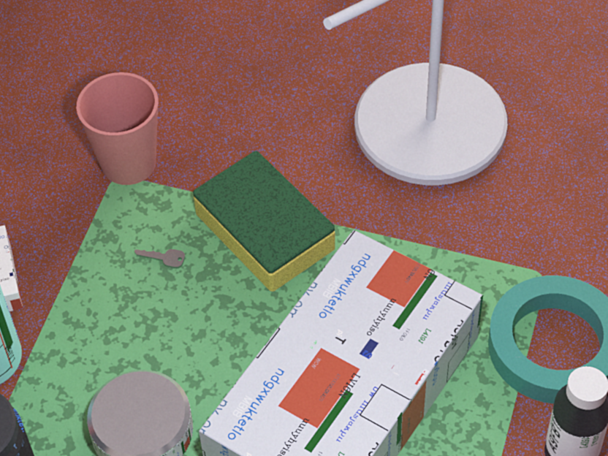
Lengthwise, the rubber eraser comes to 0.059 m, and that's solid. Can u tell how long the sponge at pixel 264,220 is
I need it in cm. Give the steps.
Distance from the camera ≈ 137.7 cm
Edge pixels: (220, 173), (309, 266)
Span in the image = √((309 − 220)² + (266 − 173)²) = 129 px
Focal length ≈ 1540 px
Real span = distance from the camera × span in the image ÷ focal length = 137.7 × 129 ÷ 1540 = 11.5 cm
